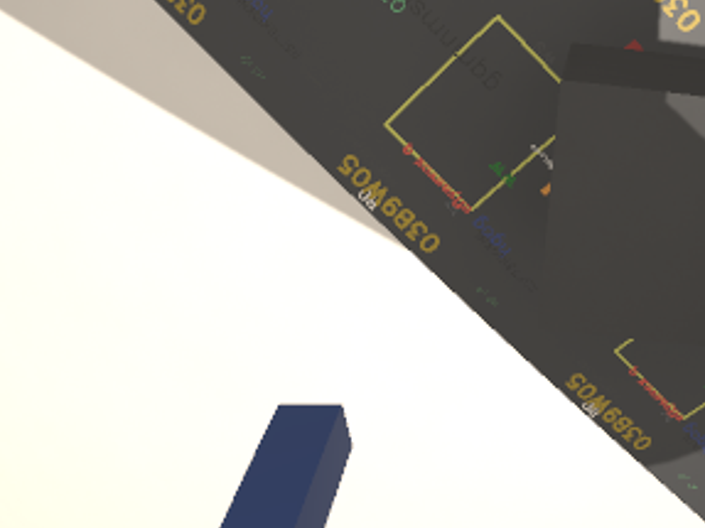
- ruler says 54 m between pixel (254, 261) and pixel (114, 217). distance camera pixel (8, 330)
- 308 mm
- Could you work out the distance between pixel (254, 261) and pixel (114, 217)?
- 54 m can't be right. It looks like about 54 mm.
